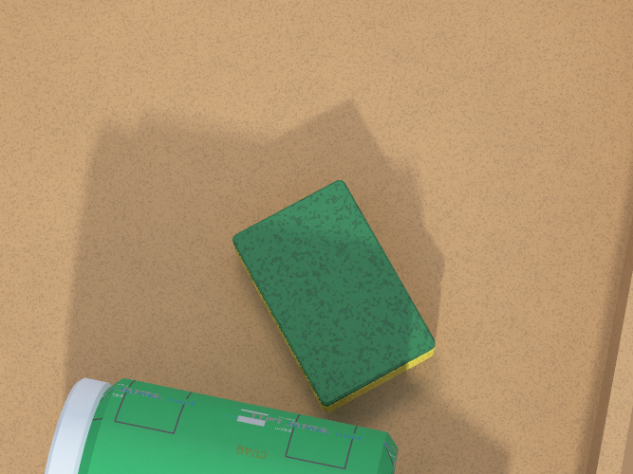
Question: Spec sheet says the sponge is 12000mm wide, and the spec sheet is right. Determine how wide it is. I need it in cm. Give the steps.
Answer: 12000mm can't be right, so I'll go by the picture.
Distance from the camera ≈ 102.9 cm
Endpoints: (277, 326), (390, 264)
Span in the image = √((390 − 277)² + (326 − 264)²) = 129 px
Focal length ≈ 2130 px
True span = distance from the camera × span in the image / focal length = 102.9 × 129 / 2130 = 6.2 cm
